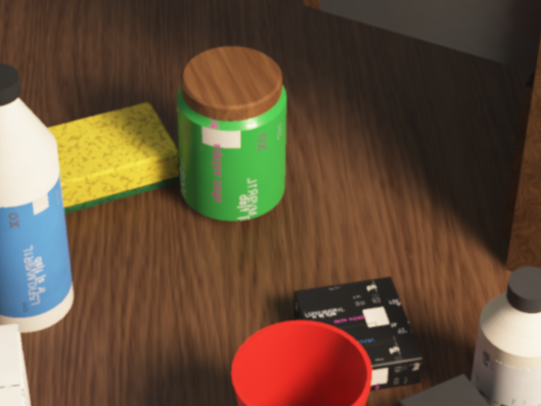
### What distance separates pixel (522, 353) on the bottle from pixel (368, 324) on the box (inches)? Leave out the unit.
5.4

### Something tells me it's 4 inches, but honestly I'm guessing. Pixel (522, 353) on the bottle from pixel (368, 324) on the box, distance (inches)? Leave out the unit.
5.4

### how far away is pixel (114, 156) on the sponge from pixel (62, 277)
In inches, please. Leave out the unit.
5.5

